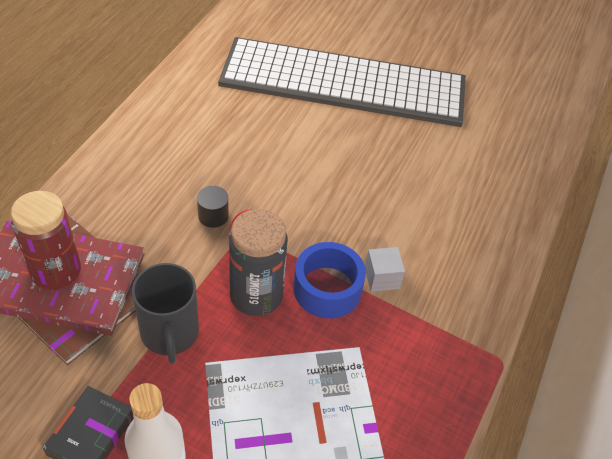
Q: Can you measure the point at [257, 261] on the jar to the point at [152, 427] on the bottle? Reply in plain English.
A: That's roughly 27.5 cm.
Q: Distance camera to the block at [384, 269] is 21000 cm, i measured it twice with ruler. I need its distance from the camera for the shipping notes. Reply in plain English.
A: Roughly 107.9 cm. The 21000 cm figure must have the wrong number or unit.
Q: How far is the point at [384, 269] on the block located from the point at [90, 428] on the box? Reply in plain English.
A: Roughly 44.3 cm in a straight line.
